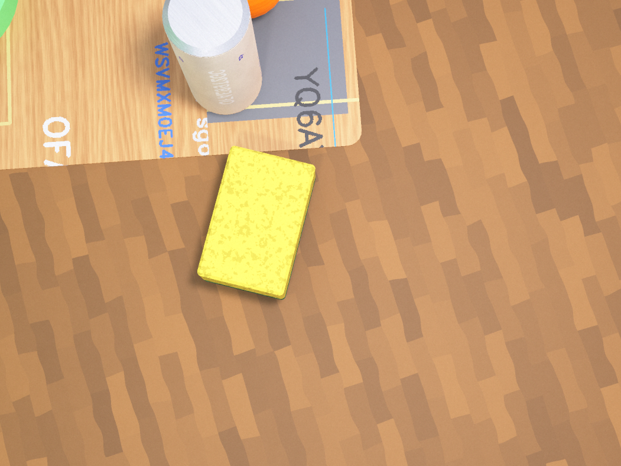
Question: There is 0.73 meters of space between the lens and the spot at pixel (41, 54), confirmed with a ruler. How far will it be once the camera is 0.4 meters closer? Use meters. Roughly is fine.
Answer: 0.33 meters

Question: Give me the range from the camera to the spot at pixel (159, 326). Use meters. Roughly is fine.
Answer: 0.7 meters

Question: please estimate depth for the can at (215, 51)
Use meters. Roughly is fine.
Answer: 0.59 meters

